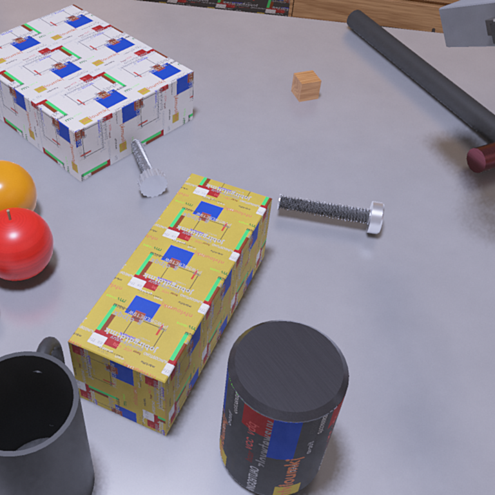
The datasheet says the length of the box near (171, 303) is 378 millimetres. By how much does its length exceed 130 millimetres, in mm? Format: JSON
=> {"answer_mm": 248}
